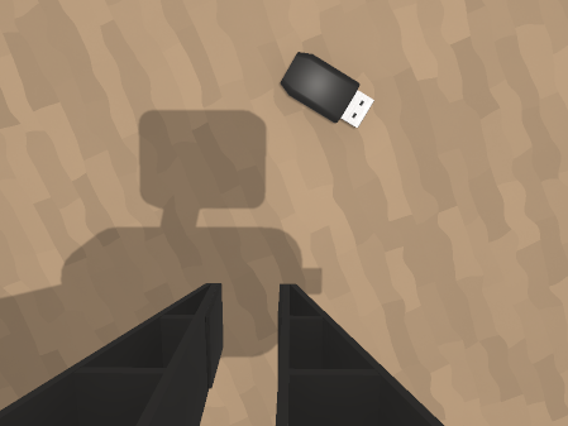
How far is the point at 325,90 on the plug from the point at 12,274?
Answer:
It's about 6.7 inches.
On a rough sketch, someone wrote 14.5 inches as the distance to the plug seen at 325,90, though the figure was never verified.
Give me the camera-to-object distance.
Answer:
Looks like 8 inches.
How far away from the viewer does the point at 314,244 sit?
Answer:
8.8 inches or so.
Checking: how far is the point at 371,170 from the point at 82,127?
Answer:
That's roughly 5.2 inches.
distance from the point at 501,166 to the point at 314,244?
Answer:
Somewhere around 3.7 inches.
